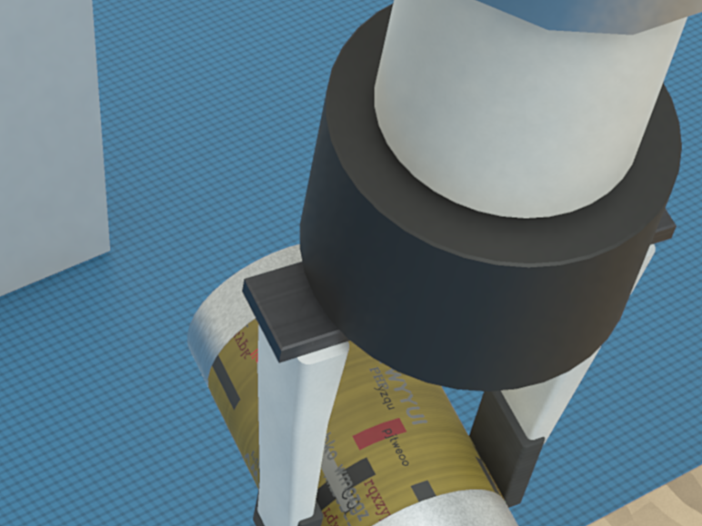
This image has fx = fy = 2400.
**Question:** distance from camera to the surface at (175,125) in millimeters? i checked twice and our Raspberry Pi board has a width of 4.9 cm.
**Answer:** 2479 millimetres.

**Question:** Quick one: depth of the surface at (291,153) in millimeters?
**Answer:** 2445 millimetres.

